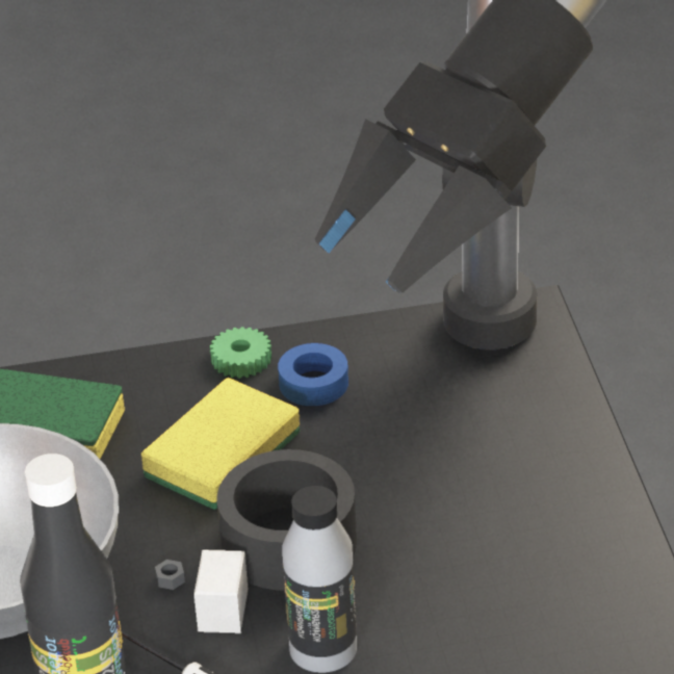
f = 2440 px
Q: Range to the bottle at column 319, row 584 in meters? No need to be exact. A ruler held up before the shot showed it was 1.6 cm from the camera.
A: Roughly 1.6 metres. The 1.6 cm figure must have the wrong number or unit.
